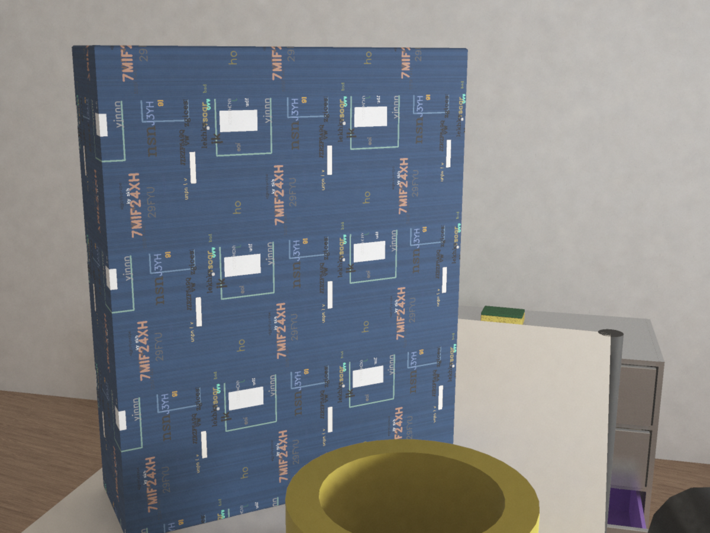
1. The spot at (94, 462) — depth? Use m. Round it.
2.97 metres
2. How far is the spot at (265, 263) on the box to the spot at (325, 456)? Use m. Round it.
0.09 metres
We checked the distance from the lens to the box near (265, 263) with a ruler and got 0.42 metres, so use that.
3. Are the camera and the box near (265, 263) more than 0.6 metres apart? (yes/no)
No
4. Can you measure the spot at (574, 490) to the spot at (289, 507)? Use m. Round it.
0.19 metres
